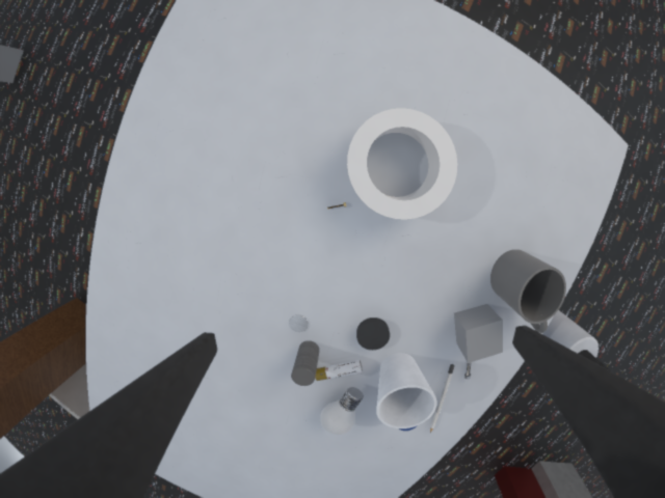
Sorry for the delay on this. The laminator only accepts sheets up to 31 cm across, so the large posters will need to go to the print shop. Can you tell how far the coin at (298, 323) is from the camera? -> Somewhere near 40 cm.
